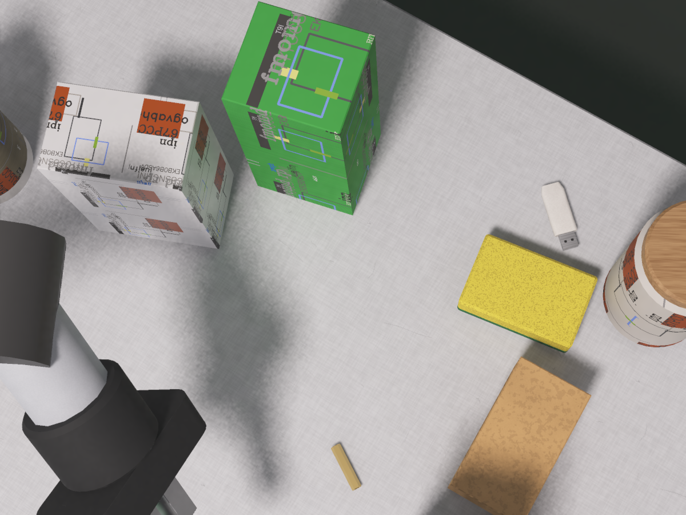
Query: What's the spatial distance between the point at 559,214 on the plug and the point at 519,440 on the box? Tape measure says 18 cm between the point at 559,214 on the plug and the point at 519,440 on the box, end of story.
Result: 18 cm
